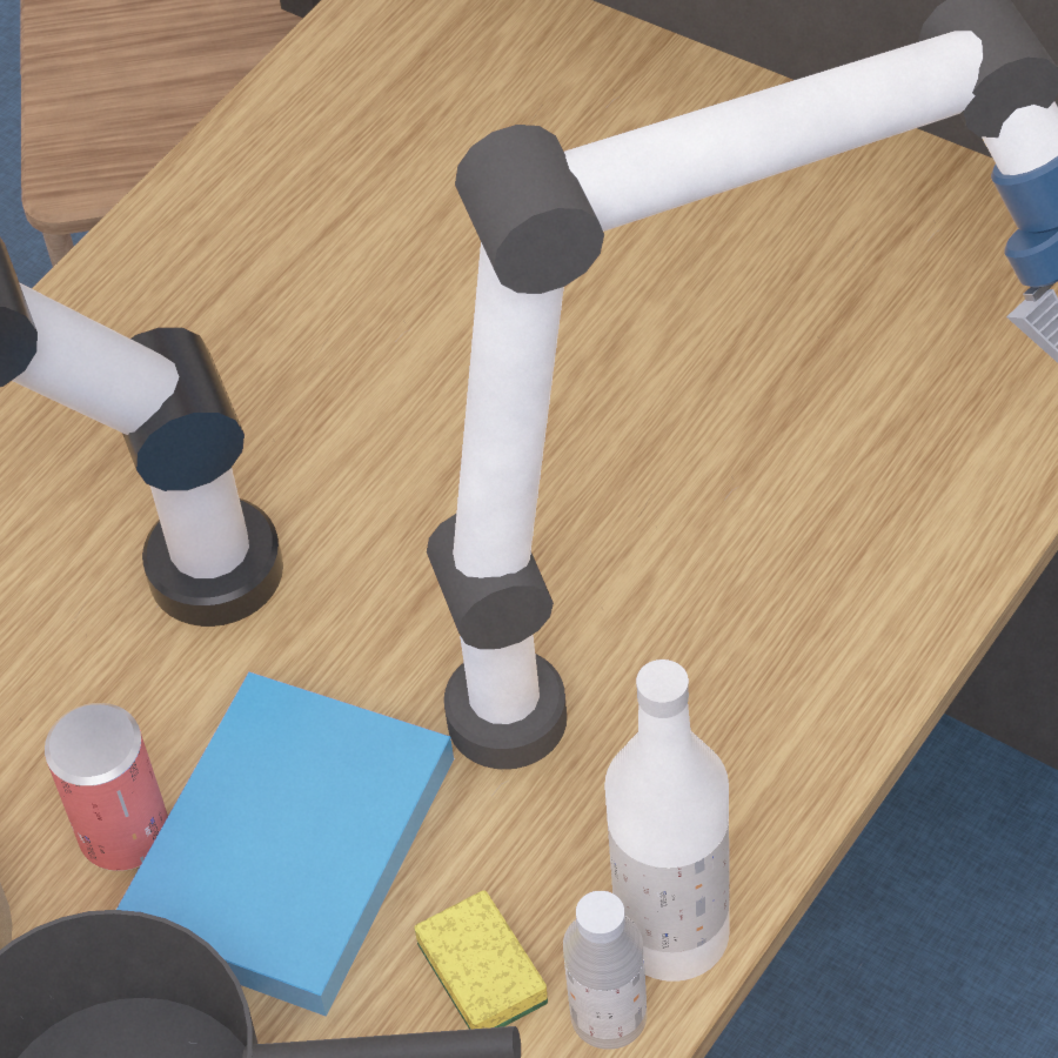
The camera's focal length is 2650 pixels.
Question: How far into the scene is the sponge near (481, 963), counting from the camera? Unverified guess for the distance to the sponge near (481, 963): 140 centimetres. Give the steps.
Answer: Real size: about 5.8 cm
Edge pixels: (444, 986), (518, 941)
Size in pixels = sqrt((518 - 444)^2 + (986 - 941)^2) = 87 px
Distance from the camera = focal length * real size / size in pixels = 2650 * 5.8 / 87 = 176.7 cm
